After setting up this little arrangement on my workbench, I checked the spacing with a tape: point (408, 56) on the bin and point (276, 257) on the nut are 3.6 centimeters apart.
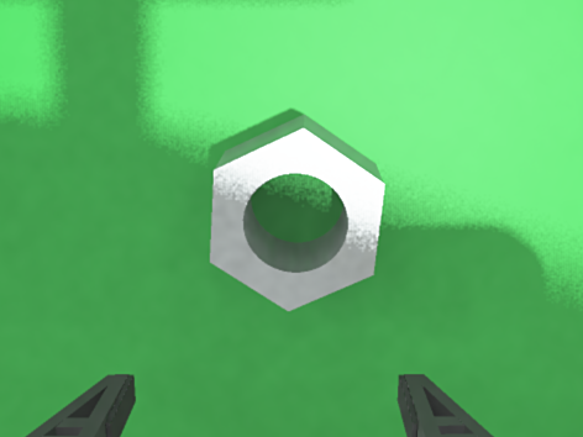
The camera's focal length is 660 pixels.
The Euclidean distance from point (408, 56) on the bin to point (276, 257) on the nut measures 3.6 centimeters.
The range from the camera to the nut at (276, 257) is 9.8 centimeters.
